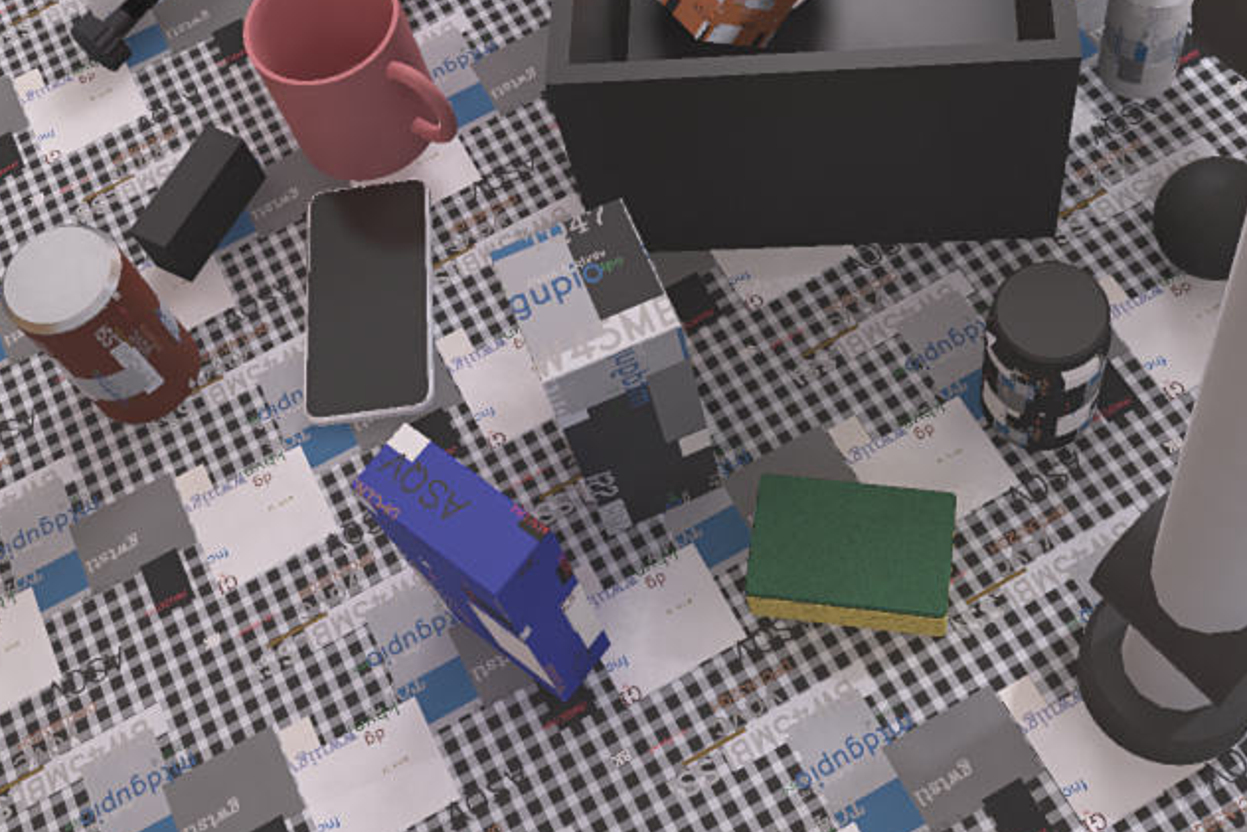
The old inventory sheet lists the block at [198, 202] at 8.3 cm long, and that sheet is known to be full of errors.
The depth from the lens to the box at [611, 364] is 74.3 cm.
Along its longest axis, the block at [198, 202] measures 9 cm.
